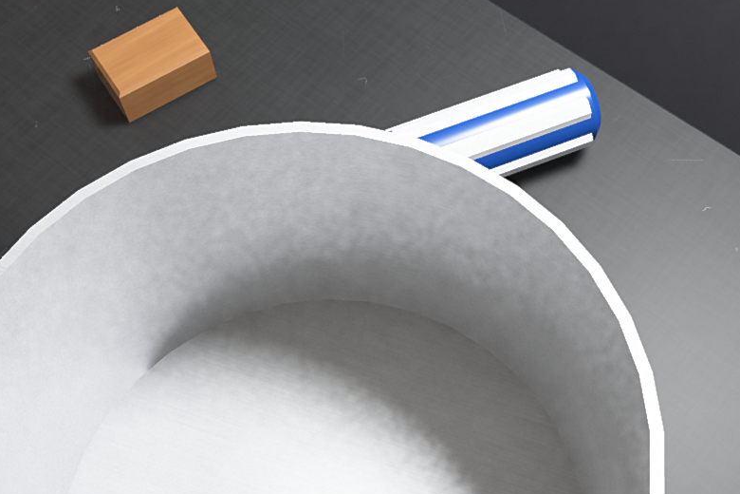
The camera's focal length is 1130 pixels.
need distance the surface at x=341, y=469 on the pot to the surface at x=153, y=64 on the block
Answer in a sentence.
The Euclidean distance from the surface at x=341, y=469 on the pot to the surface at x=153, y=64 on the block measures 159 mm.
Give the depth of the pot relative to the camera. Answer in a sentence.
The distance between the lens and the pot is 348 mm.
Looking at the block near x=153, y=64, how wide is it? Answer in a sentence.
The block near x=153, y=64 measures 37 mm across.
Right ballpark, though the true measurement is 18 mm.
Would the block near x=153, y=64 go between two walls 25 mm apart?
yes
